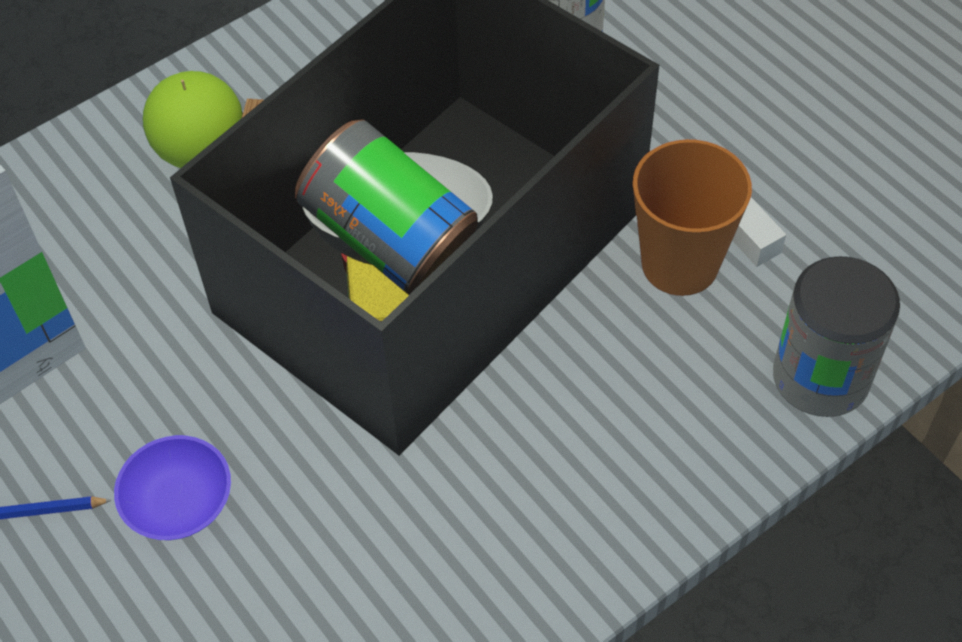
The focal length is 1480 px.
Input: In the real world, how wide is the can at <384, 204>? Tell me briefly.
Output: roughly 73 mm
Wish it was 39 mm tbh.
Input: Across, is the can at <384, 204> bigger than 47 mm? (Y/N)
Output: Y.
